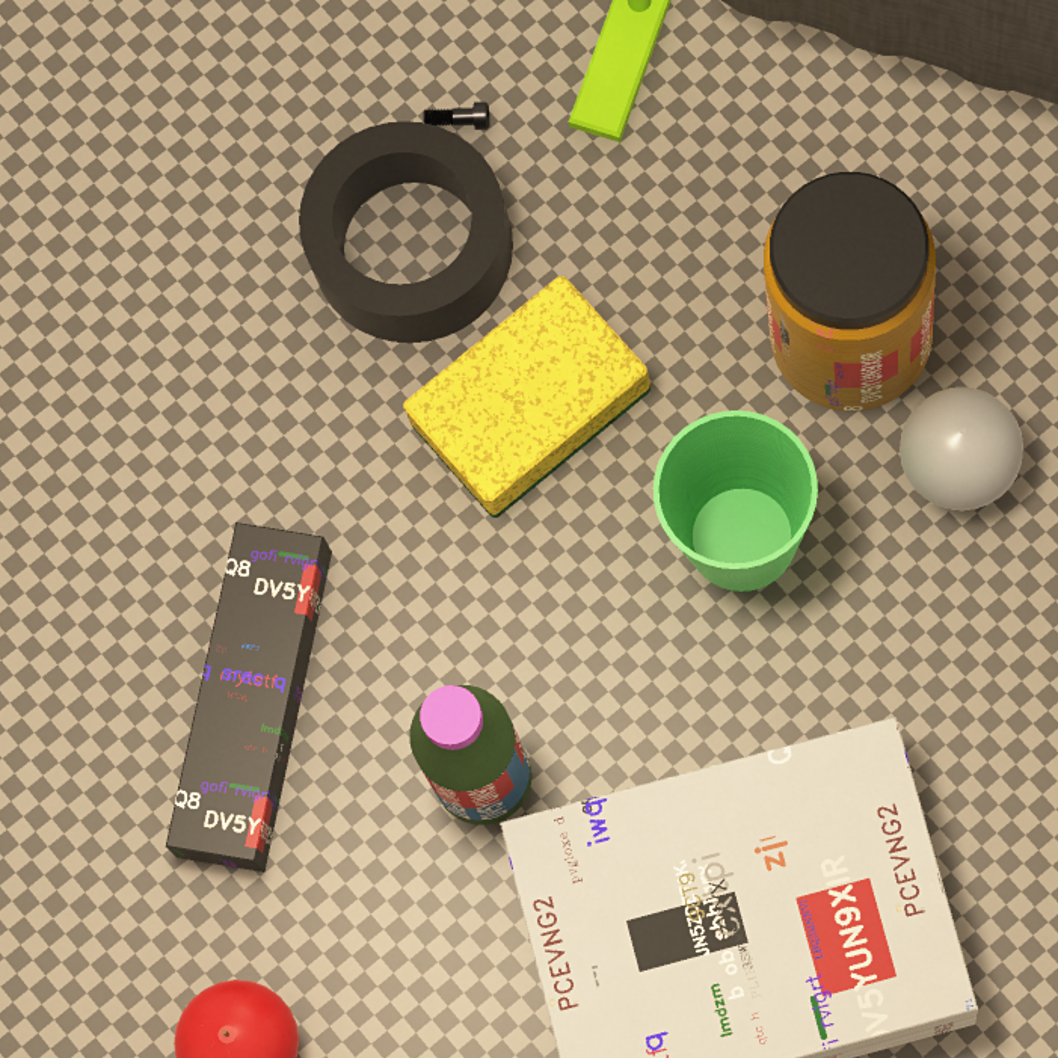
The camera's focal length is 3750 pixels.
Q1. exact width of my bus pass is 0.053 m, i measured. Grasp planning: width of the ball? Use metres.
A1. 0.07

